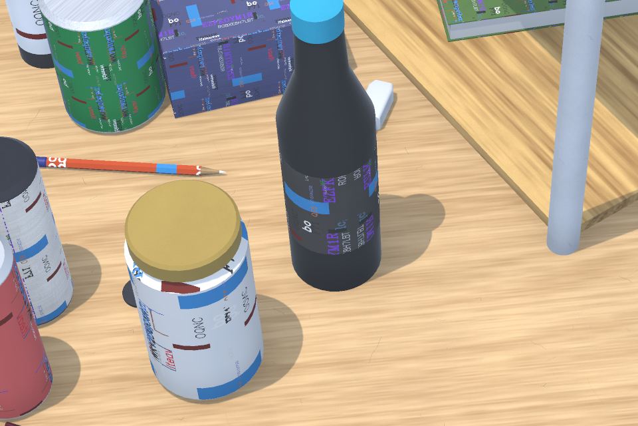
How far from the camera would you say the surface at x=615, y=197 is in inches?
43.7

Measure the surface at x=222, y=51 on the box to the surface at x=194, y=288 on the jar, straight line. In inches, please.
10.1

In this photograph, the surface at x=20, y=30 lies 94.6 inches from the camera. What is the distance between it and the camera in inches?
94.6

